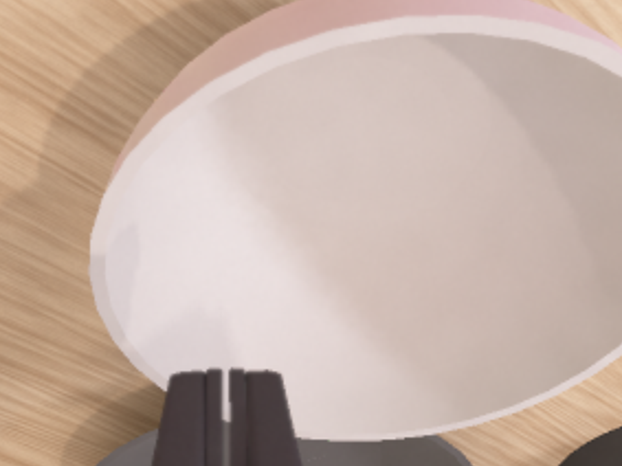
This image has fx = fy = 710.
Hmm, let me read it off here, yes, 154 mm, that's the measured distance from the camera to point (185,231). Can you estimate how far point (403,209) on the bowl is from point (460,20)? 85 mm
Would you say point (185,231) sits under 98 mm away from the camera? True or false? False
